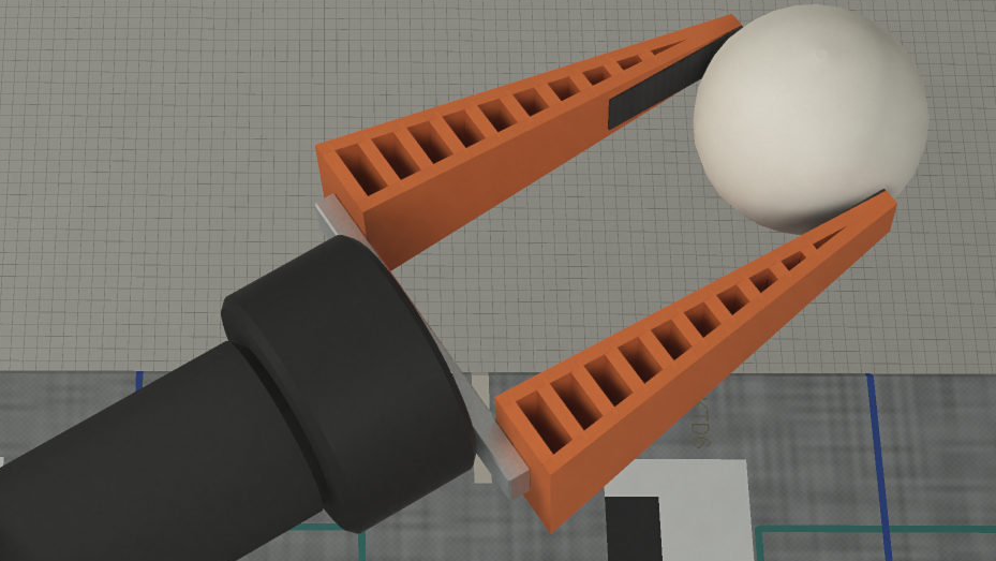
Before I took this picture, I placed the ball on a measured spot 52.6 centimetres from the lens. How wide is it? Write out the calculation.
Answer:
Depth = 52.6 cm (given)
Edges: (699, 156), (918, 72)
Size in pixels = sqrt((918 - 699)^2 + (156 - 72)^2) = 235 px
Focal length: about 2180 px
Actual size = depth * size in pixels / focal length = 52.6 * 235 / 2180 = 5.7 cm
